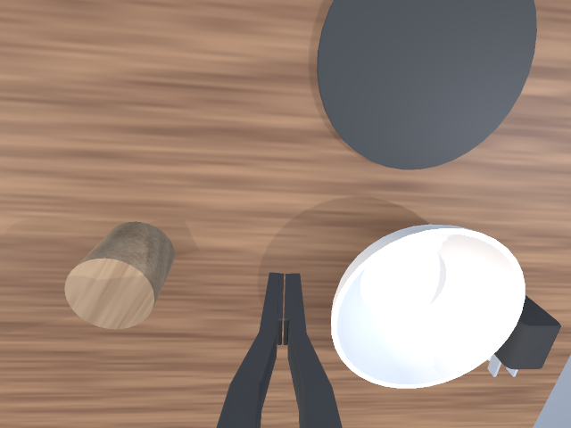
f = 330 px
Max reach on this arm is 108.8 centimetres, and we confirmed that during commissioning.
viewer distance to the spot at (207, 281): 19.5 centimetres
